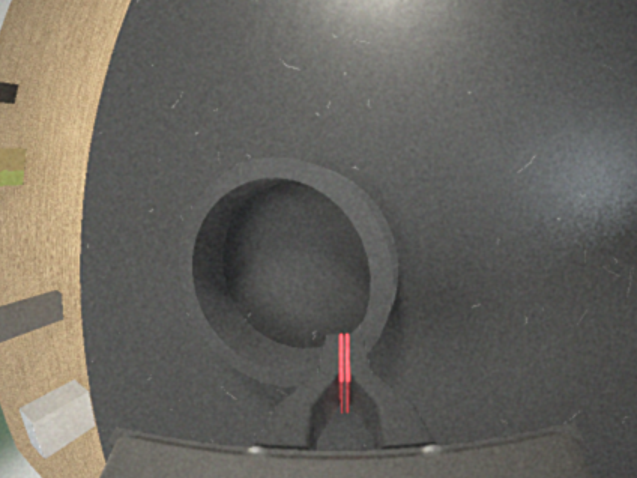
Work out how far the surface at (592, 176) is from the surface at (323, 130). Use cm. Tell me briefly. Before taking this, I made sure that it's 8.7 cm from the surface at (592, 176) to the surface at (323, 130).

The surface at (592, 176) and the surface at (323, 130) are 8.7 cm apart.

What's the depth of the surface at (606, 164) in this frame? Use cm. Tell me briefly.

The surface at (606, 164) is at a depth of 7.7 cm.

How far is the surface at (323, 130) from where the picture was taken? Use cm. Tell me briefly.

The surface at (323, 130) has a depth from the camera of 10.4 cm.

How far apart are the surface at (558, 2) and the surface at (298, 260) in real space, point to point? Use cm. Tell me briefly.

As the crow flies, the surface at (558, 2) to the surface at (298, 260) is 13 cm.

